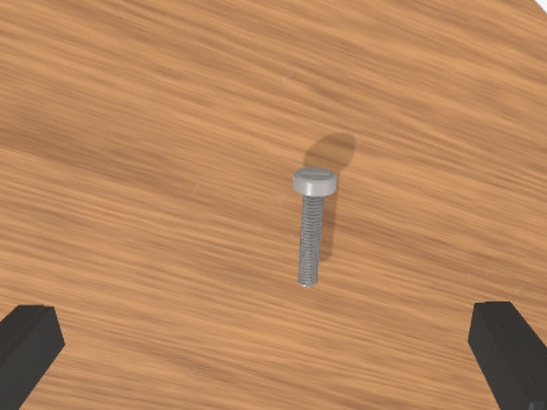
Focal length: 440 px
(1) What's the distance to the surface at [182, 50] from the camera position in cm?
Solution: around 18.6 cm
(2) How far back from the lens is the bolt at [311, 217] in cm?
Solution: around 19.8 cm
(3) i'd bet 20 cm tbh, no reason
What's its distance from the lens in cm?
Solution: around 19.8 cm
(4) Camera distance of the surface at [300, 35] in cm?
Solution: around 18 cm
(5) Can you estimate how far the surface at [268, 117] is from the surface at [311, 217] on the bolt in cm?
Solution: around 4.8 cm
